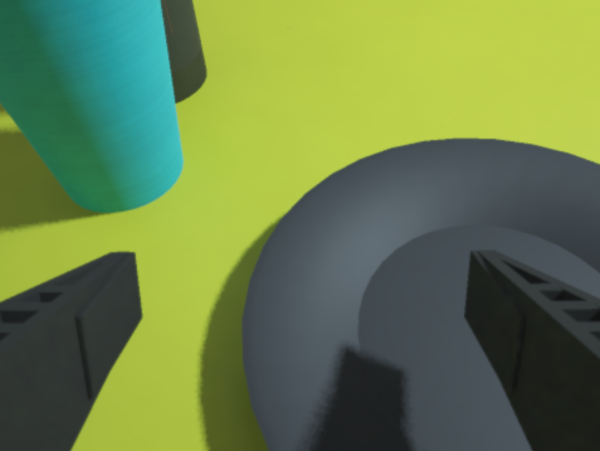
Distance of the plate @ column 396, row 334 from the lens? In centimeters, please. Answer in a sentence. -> The plate @ column 396, row 334 is at a depth of 15.1 cm.
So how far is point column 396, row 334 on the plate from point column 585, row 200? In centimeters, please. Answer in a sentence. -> Measured in 3D, the distance from point column 396, row 334 on the plate to point column 585, row 200 is 7.8 cm.
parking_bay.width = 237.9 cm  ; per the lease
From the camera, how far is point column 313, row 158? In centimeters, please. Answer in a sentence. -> The distance from the camera to point column 313, row 158 is 20.7 cm.
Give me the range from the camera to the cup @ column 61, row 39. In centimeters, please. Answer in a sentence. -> The camera sees the cup @ column 61, row 39 at a depth of 13.4 cm.
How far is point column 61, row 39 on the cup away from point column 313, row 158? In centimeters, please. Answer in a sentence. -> The 3D distance between point column 61, row 39 on the cup and point column 313, row 158 comes to 10 cm.
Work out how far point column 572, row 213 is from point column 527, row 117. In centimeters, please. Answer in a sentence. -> Going straight from point column 572, row 213 to point column 527, row 117 covers 6.2 cm.
